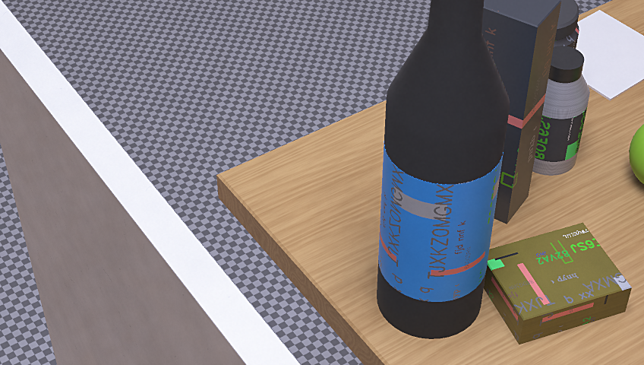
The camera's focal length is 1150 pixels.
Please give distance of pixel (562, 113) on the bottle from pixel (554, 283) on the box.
14.7 cm
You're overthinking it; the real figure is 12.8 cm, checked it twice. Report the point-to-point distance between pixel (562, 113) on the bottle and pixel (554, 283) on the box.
12.8 cm
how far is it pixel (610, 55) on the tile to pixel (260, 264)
102.8 cm
